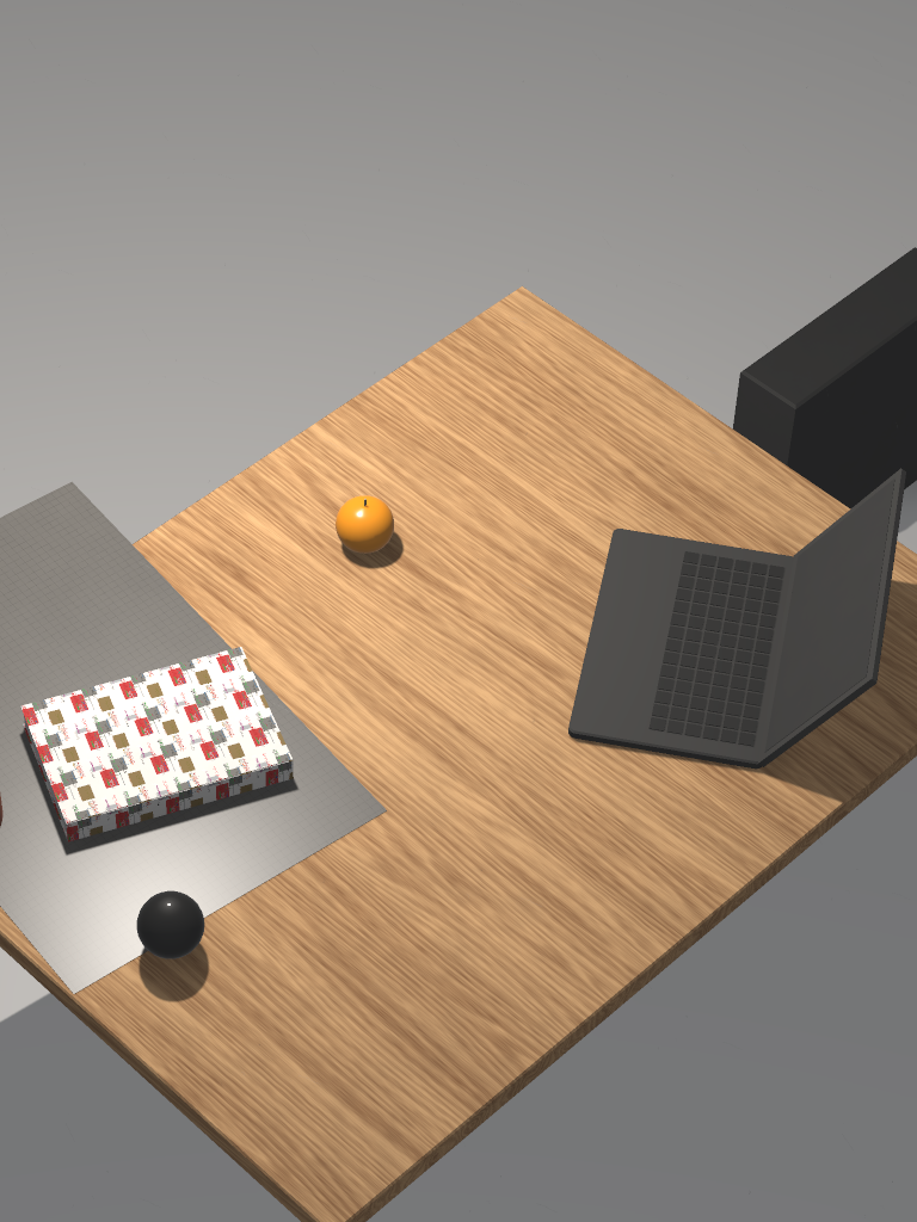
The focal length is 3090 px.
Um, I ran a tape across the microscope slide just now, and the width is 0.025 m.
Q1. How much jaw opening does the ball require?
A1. approx. 0.06 m

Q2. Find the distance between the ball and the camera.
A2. approx. 3.01 m

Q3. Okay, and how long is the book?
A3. approx. 0.25 m

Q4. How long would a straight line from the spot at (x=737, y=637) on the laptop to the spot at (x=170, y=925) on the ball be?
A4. approx. 0.73 m

